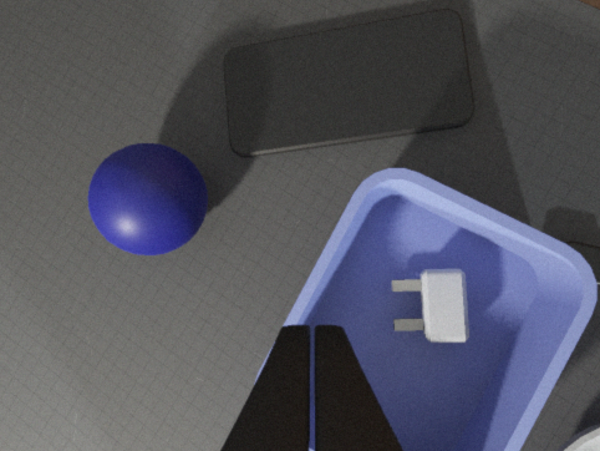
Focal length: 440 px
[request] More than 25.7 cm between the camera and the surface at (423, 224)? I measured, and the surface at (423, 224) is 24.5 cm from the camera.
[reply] No
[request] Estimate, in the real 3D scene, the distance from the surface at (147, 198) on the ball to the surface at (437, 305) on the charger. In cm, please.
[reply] 15.4 cm
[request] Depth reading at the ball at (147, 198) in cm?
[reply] 21.8 cm
